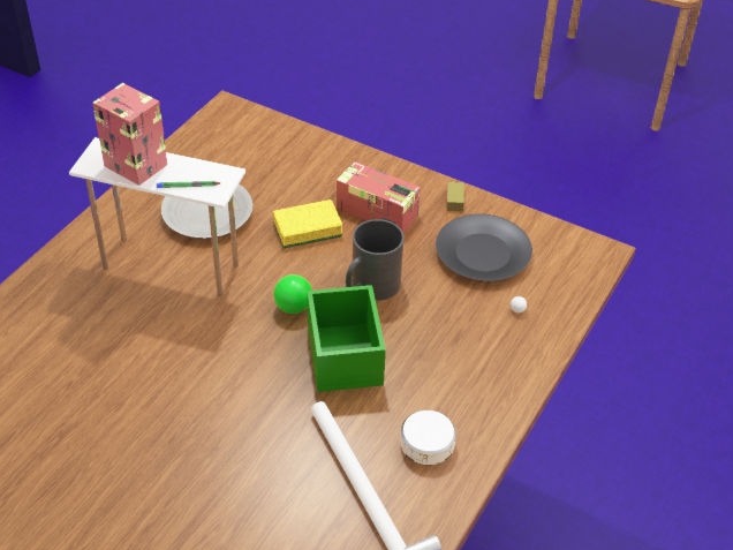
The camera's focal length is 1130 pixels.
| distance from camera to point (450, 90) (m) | 3.62 |
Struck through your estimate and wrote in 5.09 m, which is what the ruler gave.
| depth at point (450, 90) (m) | 5.09 |
